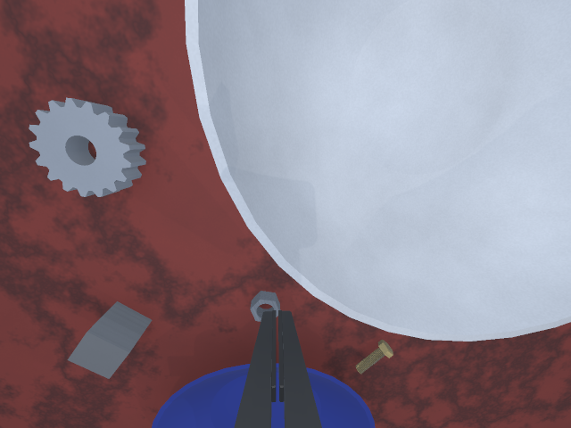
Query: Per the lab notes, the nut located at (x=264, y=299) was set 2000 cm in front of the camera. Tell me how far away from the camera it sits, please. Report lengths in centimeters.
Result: I think there's been a mix-up: it looks like 13.7 cm, not 2000 cm.
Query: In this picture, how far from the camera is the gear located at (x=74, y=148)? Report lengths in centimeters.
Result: I'd say 10.7 cm.
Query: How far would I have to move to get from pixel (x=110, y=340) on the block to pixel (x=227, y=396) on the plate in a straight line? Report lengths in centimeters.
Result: Looks like 9.2 cm.
